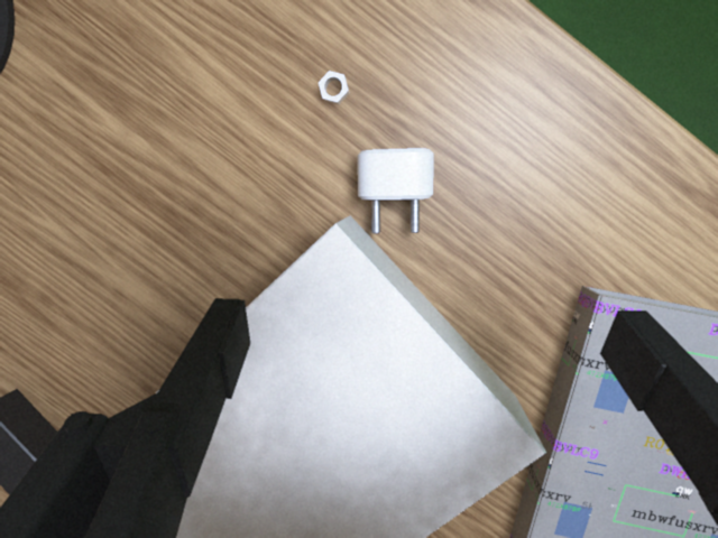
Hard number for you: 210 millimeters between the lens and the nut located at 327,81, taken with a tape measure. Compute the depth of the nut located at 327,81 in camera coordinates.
210 millimeters

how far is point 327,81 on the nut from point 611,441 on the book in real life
223 millimeters

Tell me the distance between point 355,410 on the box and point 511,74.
171 millimeters

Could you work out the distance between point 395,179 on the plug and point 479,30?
82 millimeters

